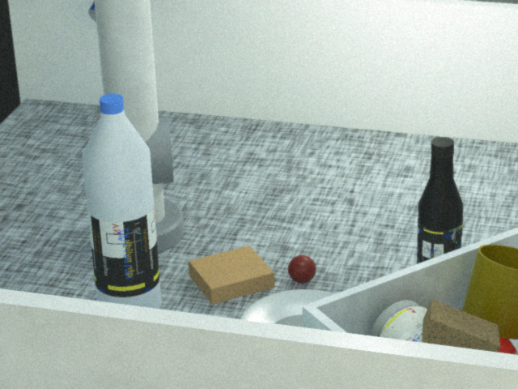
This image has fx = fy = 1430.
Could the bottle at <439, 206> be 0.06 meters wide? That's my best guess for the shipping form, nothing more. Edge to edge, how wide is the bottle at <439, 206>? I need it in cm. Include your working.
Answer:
Distance from the camera ≈ 189.6 cm
Edge pixels: (419, 200), (461, 201)
Apparent size = √((461 − 419)² + (201 − 200)²) = 42 px
Physical size = distance from the camera × apparent size ÷ focal length = 189.6 × 42 ÷ 1430 = 5.6 cm
